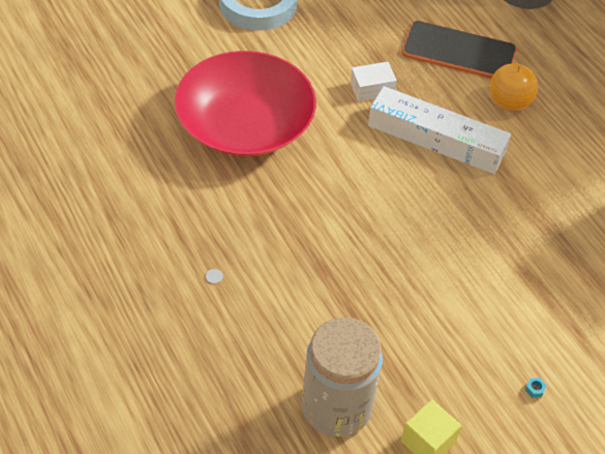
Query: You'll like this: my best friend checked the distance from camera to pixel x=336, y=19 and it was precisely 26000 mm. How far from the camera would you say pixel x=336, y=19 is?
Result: That 26000 mm doesn't fit this picture. I'd estimate 1587 mm.
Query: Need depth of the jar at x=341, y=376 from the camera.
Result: 1101 mm
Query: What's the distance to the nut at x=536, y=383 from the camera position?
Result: 1243 mm
